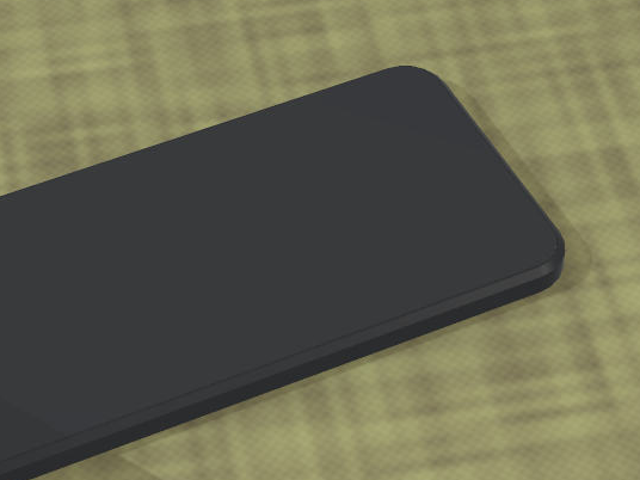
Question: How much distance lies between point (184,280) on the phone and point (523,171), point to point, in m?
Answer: 0.087

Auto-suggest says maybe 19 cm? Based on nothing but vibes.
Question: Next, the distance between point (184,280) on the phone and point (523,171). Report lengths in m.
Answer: 0.087

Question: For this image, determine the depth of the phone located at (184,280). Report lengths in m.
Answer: 0.55

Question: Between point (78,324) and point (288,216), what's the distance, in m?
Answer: 0.054

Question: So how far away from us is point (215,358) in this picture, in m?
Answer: 0.535

